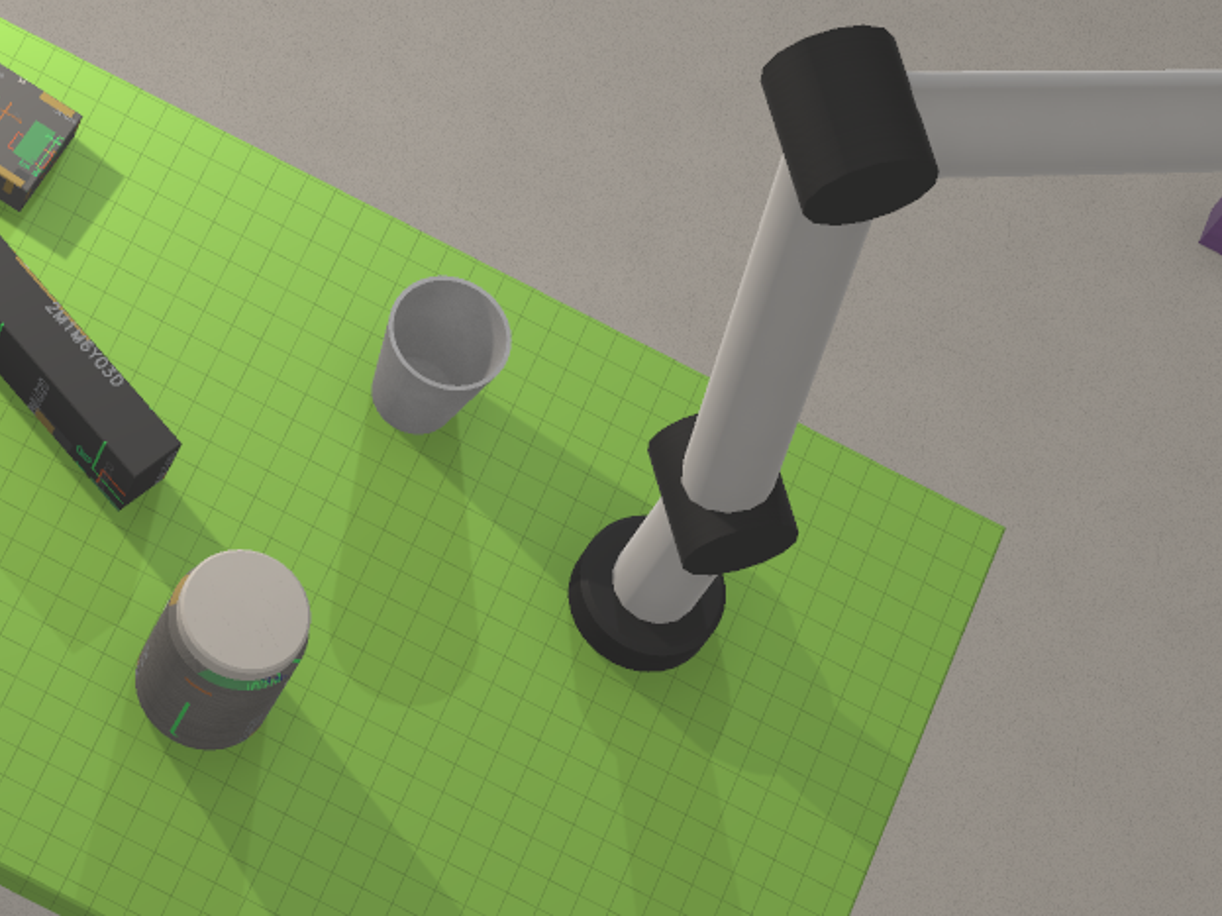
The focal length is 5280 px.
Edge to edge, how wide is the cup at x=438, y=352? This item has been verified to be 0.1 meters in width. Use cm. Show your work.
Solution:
Physical size = 10.0 cm (as stated)
No estimate is needed, so the answer is 10.0 cm.
